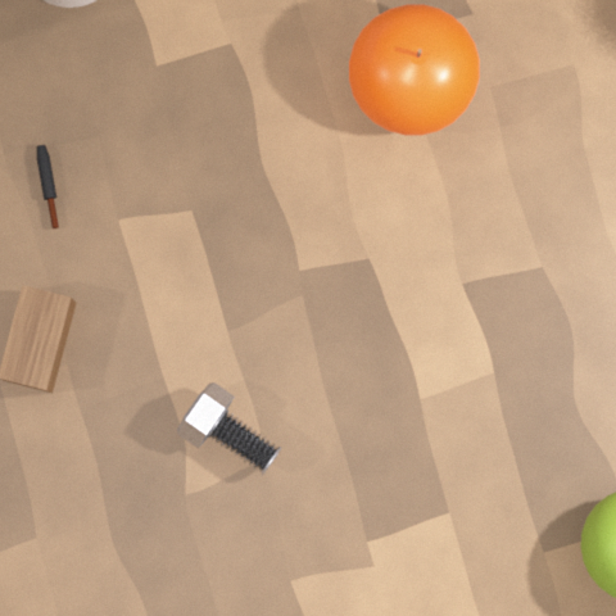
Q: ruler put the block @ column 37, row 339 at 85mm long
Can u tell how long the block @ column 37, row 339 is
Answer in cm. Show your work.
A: Real span: about 8.5 cm (given)
So the length is 8.5 cm.
